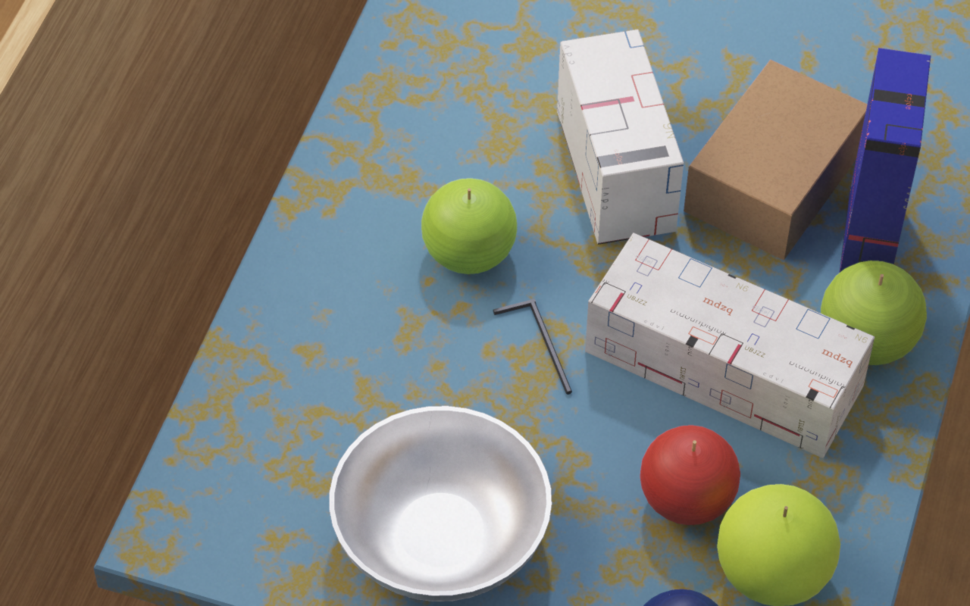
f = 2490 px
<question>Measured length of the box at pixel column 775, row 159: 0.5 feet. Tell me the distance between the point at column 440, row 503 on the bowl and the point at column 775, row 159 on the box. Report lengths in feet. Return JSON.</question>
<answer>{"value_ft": 1.3}</answer>
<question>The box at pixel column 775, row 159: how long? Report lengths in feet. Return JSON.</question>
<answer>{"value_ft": 0.5}</answer>
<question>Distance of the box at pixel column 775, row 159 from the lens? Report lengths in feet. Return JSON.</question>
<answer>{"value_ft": 6.7}</answer>
